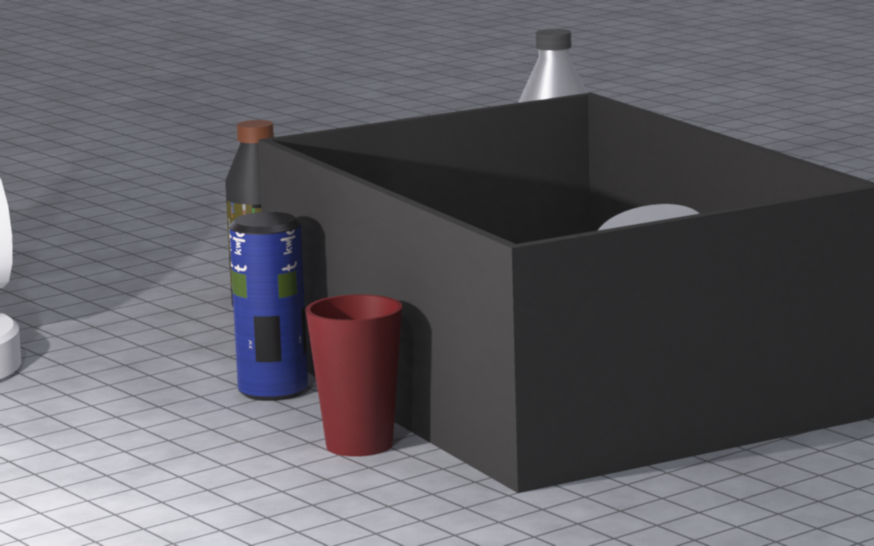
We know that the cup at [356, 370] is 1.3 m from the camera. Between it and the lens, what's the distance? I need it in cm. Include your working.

Depth = 130.0 cm (your figure)
So the depth is 130.0 cm.
